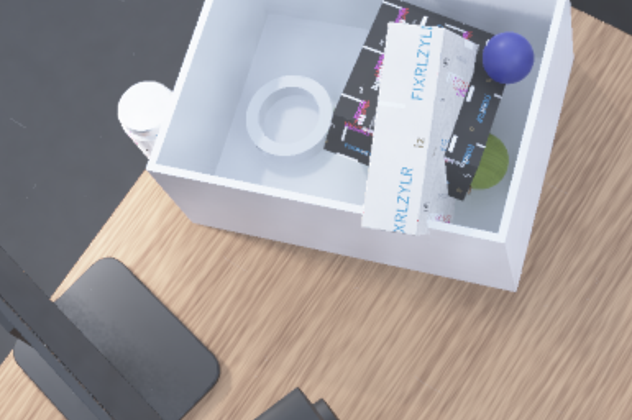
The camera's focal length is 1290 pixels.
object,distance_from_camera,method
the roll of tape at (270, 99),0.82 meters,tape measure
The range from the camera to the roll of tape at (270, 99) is 0.82 meters.
